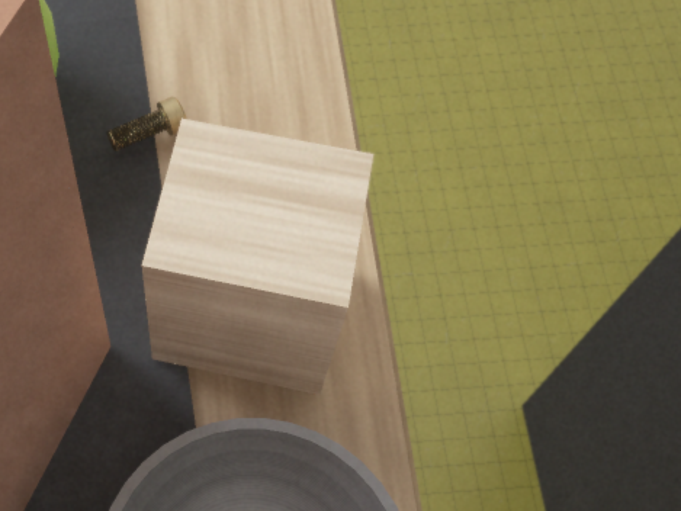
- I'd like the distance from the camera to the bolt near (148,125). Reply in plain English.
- Roughly 35.1 cm.
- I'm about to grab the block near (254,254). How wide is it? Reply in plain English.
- Something like 5.1 cm.
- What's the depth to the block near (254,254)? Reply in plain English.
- 26.2 cm.
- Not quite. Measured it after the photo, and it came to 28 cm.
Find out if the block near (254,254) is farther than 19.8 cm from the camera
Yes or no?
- yes
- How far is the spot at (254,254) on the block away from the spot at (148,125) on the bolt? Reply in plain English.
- It comes to 10.8 cm.
